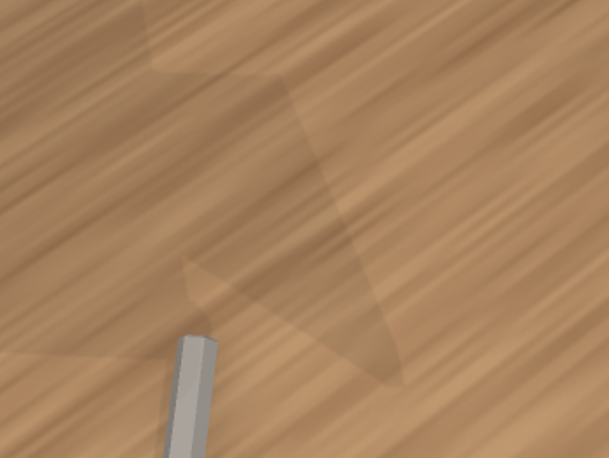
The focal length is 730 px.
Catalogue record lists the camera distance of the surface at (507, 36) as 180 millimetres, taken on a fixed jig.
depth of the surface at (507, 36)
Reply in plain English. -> The depth of the surface at (507, 36) is 180 millimetres.
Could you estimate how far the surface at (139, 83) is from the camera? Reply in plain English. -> Seen from the camera, the surface at (139, 83) lies at a depth of 180 millimetres.
